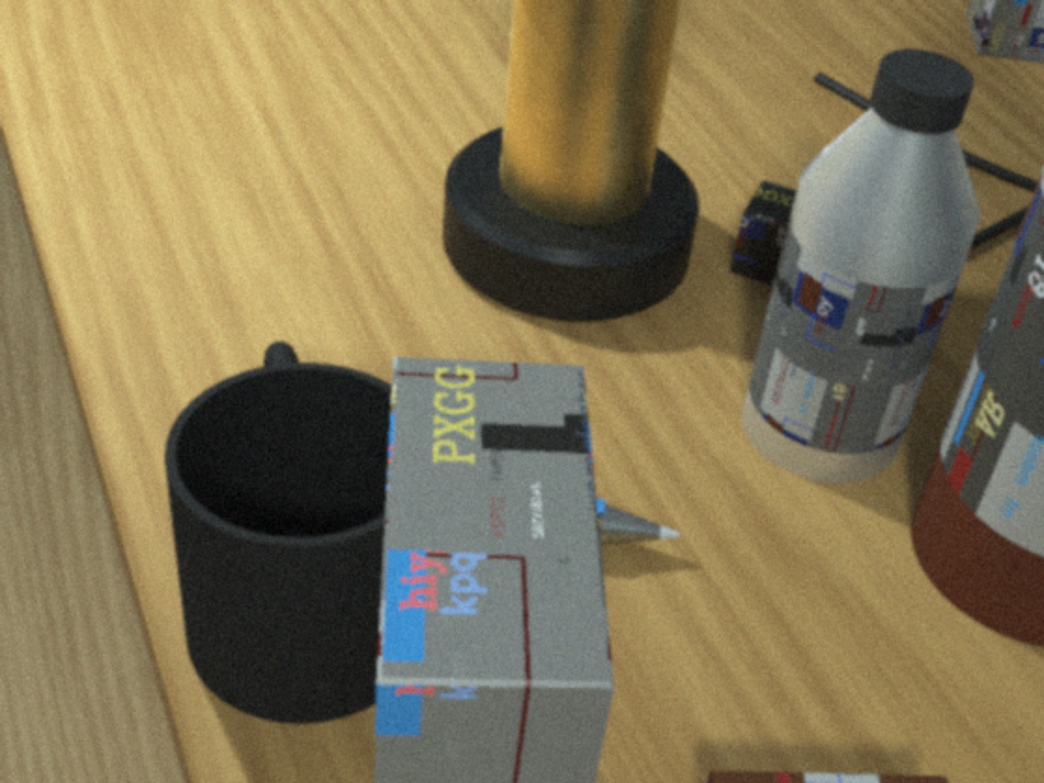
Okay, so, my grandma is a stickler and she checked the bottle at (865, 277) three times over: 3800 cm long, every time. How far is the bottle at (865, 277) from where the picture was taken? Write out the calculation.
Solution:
3800 cm can't be right, so I'll go by the picture.
Actual size: about 15.7 cm
Edges: (797, 475), (937, 55)
Size in pixels = sqrt((937 - 797)^2 + (475 - 55)^2) = 443 px
Focal length: about 1450 px
Depth = focal length * actual size / size in pixels = 1450 * 15.7 / 443 = 51.4 cm
